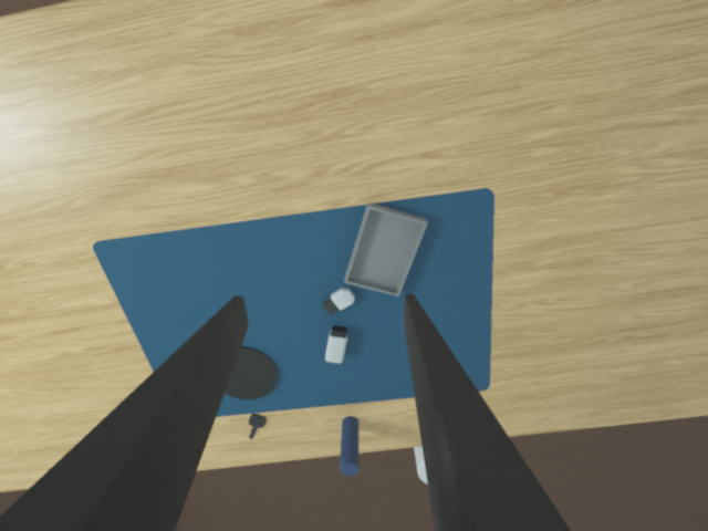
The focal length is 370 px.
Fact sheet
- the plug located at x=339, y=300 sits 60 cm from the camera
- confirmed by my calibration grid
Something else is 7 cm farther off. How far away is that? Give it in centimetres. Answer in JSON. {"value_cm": 67}
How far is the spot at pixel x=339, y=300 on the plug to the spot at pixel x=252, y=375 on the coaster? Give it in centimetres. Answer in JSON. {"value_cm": 23.9}
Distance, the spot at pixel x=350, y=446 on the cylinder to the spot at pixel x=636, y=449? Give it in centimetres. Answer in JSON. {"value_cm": 257.4}
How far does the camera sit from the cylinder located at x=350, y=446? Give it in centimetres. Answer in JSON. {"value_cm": 67.5}
